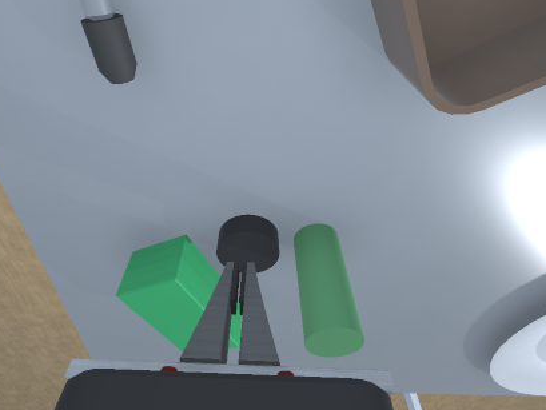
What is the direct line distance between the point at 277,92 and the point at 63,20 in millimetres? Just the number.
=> 114
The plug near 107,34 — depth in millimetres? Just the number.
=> 145
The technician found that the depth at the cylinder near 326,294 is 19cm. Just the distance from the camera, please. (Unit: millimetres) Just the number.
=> 190
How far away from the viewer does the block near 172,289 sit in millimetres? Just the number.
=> 211
